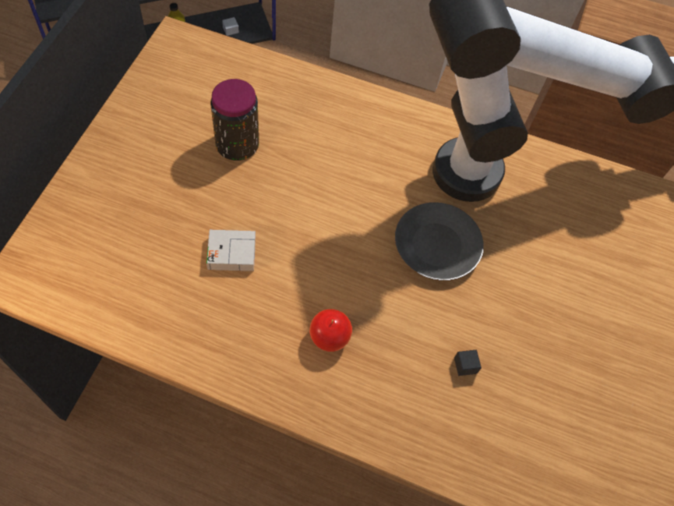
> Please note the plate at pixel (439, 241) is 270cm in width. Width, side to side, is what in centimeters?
About 15.7cm, going by the photo. Is 270cm a typo?
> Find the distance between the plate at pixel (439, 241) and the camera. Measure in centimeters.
131.2cm
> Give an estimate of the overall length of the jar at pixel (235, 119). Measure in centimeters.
15.7cm
